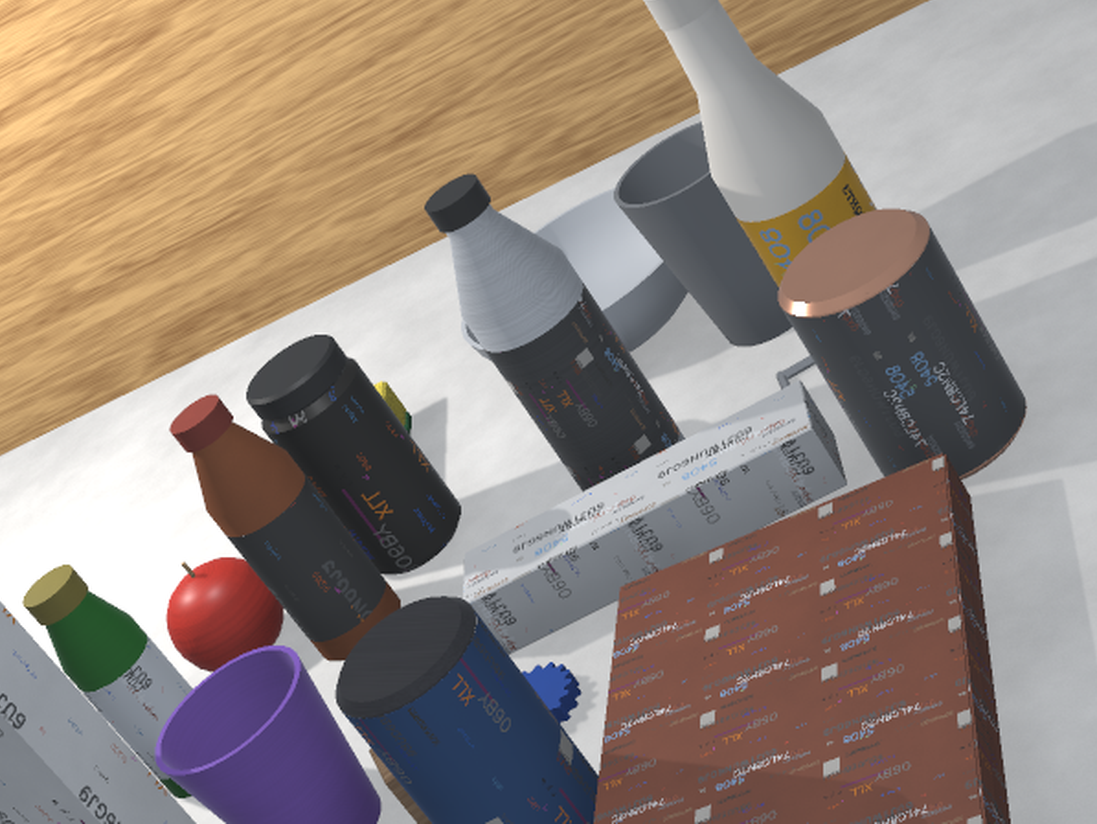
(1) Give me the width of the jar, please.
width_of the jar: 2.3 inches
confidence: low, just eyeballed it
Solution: approximately 2.2 inches
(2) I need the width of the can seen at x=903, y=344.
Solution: approximately 2.8 inches
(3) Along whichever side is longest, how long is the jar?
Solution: approximately 5.4 inches
